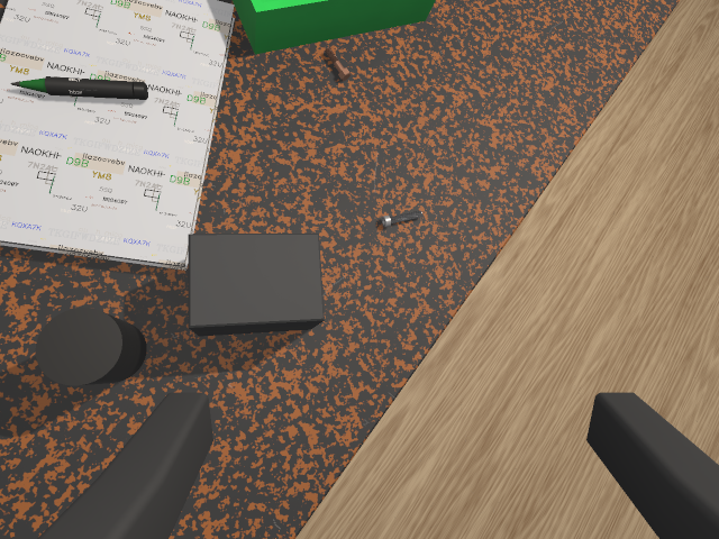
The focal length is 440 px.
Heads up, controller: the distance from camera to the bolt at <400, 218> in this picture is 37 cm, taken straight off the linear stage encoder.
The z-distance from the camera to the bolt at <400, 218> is 37 cm.
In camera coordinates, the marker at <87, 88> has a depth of 31.1 cm.
